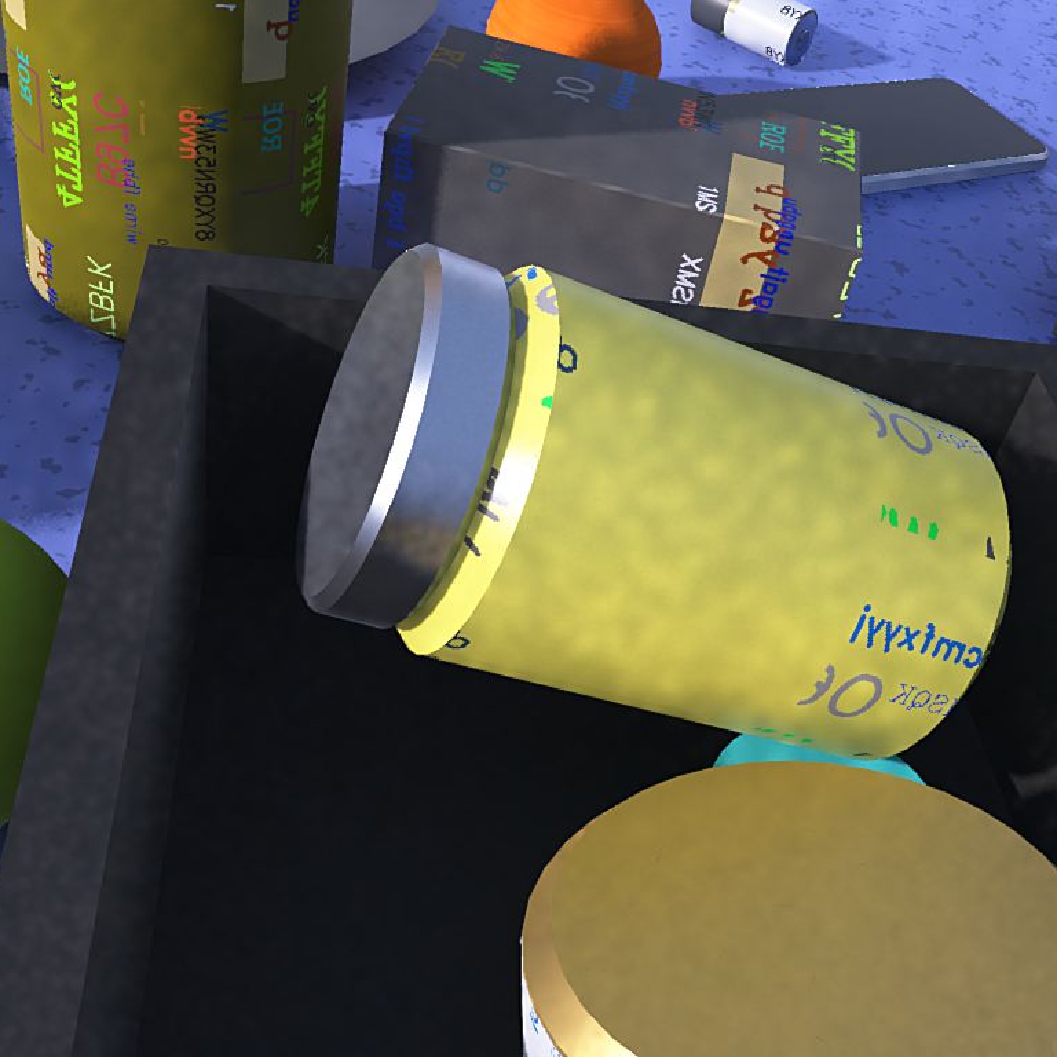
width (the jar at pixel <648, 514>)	64 mm
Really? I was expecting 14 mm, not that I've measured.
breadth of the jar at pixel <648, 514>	64 mm
